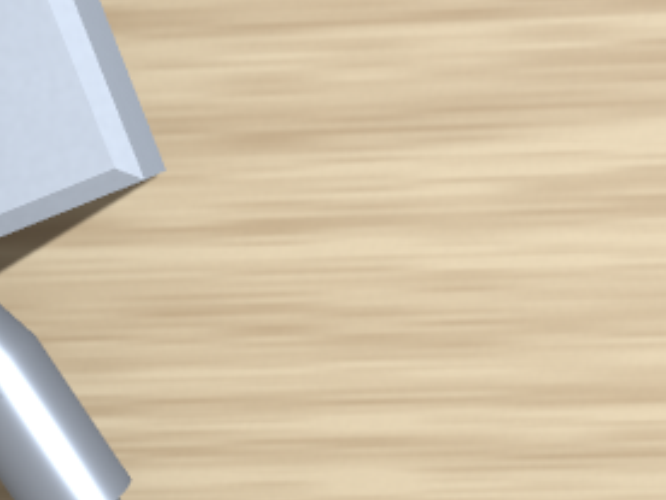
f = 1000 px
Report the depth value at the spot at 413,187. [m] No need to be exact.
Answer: about 0.1 m
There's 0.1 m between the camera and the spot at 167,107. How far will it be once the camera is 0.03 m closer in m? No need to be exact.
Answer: 0.07 m
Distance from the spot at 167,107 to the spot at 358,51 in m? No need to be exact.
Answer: about 0.02 m
